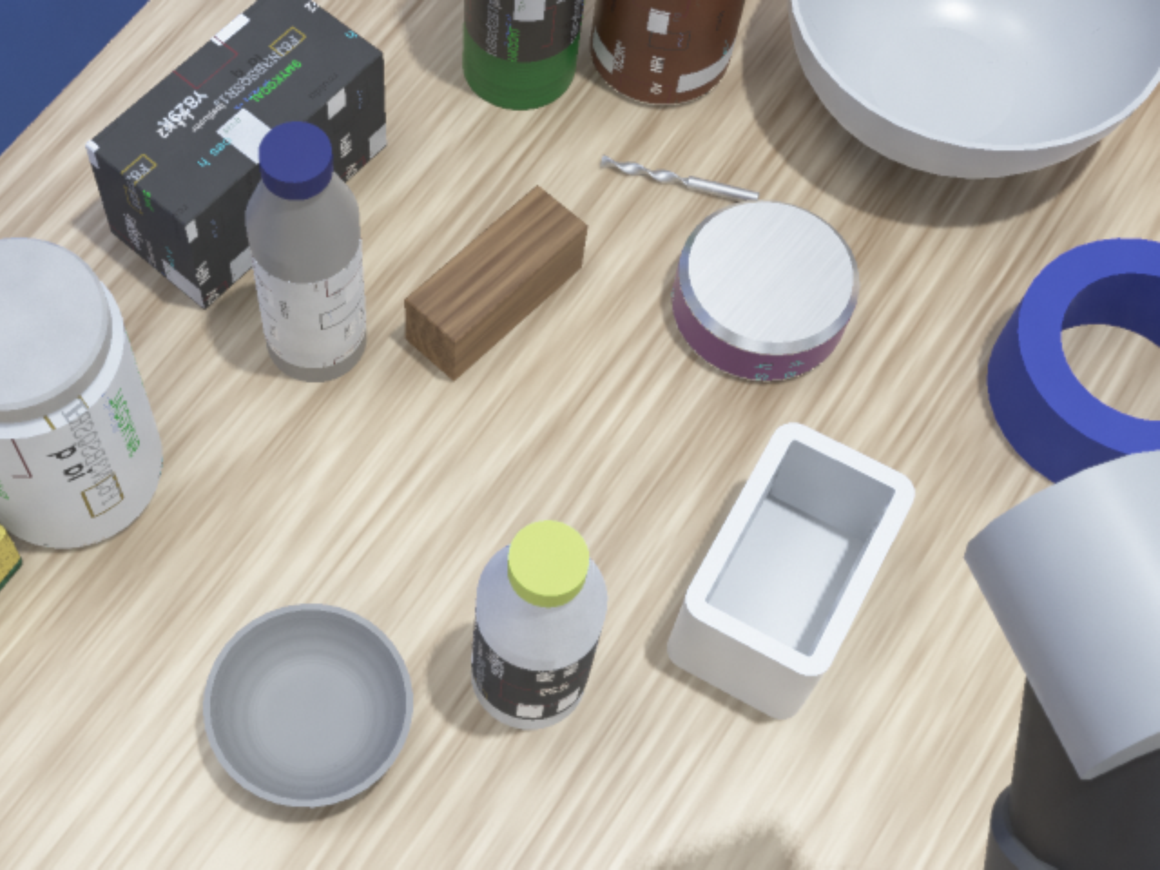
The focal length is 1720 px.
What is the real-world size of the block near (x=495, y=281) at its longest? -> Approx. 98 mm.
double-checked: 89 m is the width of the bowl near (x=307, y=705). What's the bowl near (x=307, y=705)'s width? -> It looks closer to 89 mm, so I'd double-check that 89 m.
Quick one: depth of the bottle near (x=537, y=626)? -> Approx. 654 mm.
